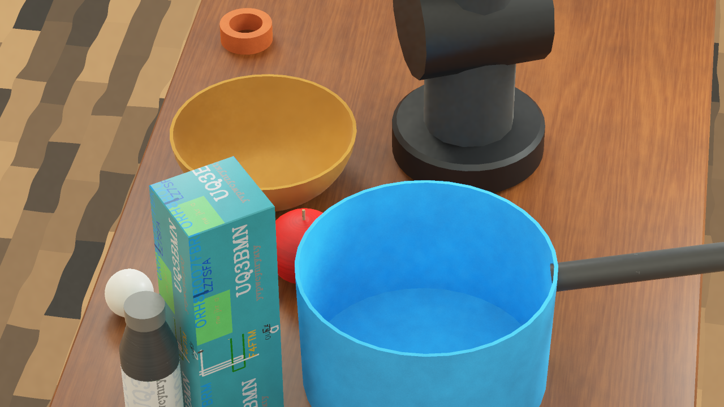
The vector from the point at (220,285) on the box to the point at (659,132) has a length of 0.55 m.
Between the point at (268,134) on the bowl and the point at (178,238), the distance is 0.41 m.
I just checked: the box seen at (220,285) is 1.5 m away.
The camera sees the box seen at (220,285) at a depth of 1.5 m.
